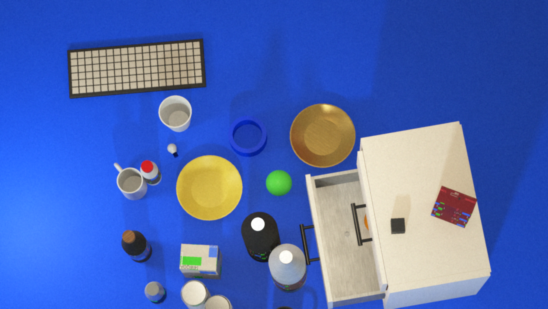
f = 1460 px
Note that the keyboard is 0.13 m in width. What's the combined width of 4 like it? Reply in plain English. Going by the figure you gave, it's 0.52 m.
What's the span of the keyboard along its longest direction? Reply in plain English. 0.35 m end to end.
